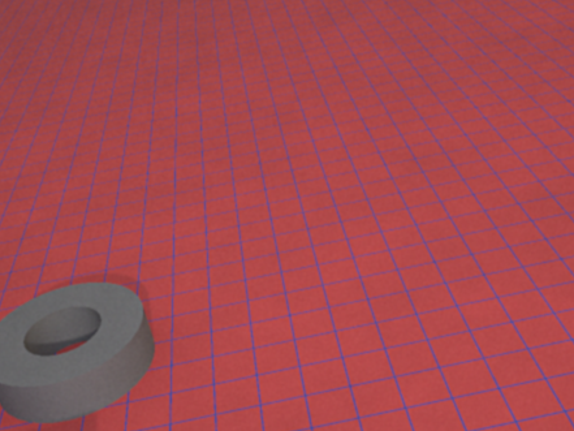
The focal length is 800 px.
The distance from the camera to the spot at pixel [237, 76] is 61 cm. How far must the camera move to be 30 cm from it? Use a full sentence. Going by the figure you gave, it's 31 cm.
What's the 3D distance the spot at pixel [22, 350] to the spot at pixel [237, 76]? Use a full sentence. The distance from the spot at pixel [22, 350] to the spot at pixel [237, 76] is 34.1 cm.
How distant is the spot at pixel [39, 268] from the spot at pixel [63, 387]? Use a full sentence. The distance from the spot at pixel [63, 387] to the spot at pixel [39, 268] is 12.5 cm.
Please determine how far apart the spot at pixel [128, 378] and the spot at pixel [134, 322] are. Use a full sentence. A string stretched from the spot at pixel [128, 378] to the spot at pixel [134, 322] would measure 2.3 cm.
